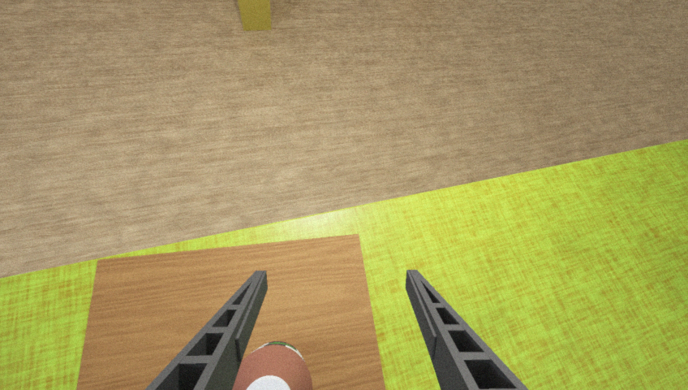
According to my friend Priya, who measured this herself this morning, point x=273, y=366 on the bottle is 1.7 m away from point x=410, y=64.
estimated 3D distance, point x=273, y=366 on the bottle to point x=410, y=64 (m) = 1.7
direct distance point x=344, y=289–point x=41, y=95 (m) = 1.553
